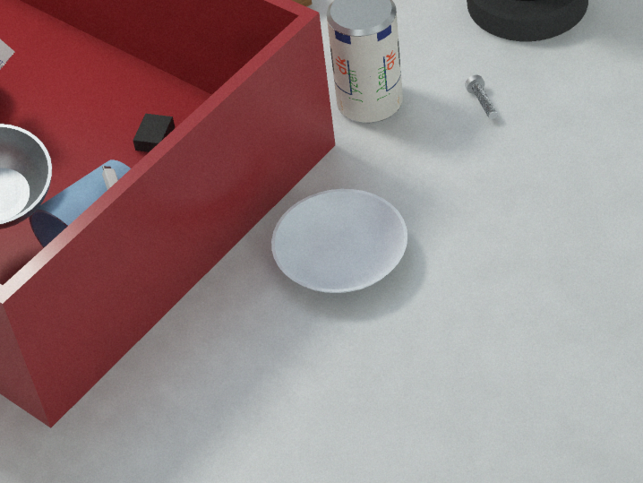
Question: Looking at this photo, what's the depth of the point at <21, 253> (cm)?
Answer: ~145 cm

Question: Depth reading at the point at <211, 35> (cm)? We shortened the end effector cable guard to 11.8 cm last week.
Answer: ~150 cm

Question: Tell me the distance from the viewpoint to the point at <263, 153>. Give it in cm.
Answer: ~141 cm

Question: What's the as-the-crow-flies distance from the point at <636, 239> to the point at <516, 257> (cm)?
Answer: ~11 cm

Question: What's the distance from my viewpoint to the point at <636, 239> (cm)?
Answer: ~140 cm

